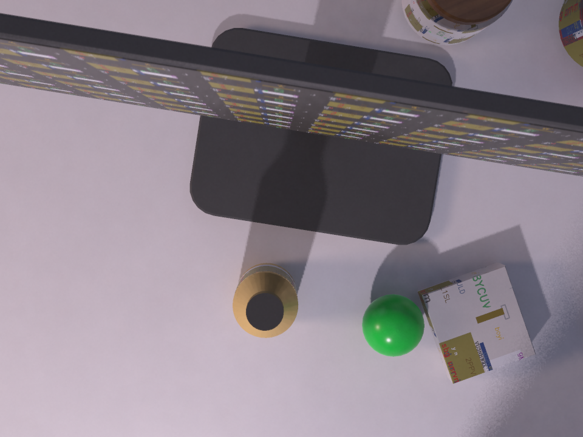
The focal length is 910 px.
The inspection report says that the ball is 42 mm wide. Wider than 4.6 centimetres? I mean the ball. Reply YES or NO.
NO
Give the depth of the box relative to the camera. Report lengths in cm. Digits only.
62.9
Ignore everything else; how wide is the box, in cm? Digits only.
6.3
